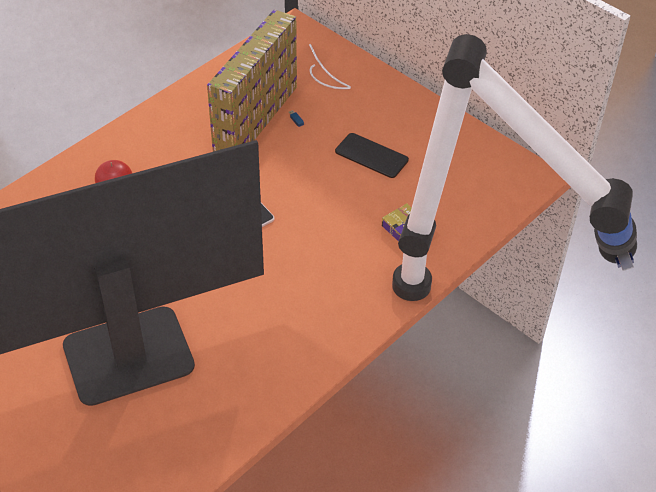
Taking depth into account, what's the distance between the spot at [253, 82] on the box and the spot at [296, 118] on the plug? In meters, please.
0.18
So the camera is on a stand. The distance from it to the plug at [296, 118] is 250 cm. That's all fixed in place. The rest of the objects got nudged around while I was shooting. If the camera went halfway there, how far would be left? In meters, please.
1.25
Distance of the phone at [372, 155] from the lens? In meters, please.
2.43
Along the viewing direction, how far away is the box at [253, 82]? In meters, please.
2.35
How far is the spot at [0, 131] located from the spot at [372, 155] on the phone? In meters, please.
1.44
